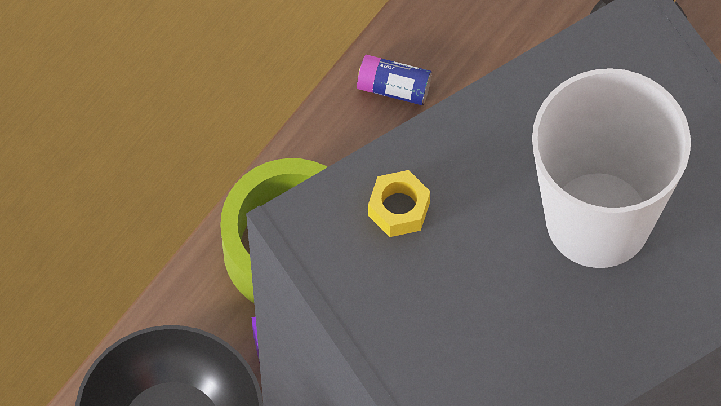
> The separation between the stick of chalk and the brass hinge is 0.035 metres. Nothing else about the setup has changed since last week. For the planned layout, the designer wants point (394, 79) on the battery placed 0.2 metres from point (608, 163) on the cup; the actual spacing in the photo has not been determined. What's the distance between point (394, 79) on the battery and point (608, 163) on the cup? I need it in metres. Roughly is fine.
Around 0.5 metres.
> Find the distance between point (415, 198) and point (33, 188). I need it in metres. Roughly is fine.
Around 1.4 metres.
